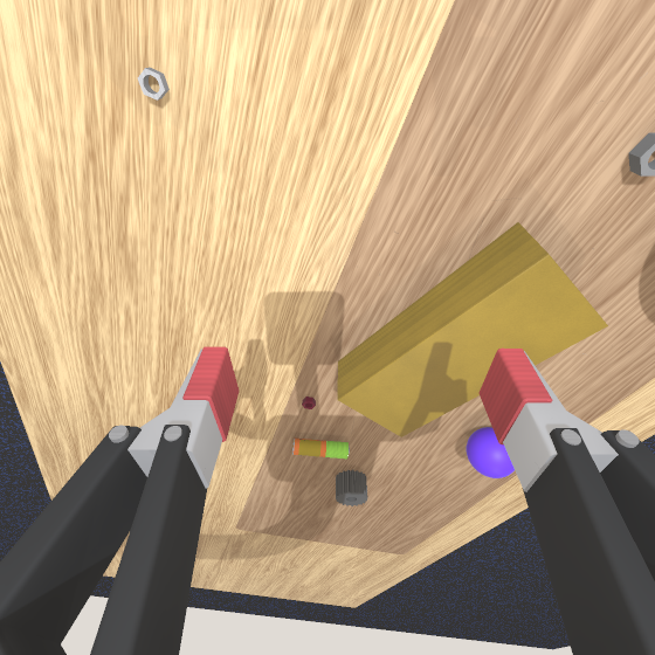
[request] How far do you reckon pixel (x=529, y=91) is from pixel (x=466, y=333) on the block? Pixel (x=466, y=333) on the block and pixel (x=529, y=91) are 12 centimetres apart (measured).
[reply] 12 centimetres
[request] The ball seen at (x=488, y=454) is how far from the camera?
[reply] 30 centimetres
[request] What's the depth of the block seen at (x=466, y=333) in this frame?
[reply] 20 centimetres
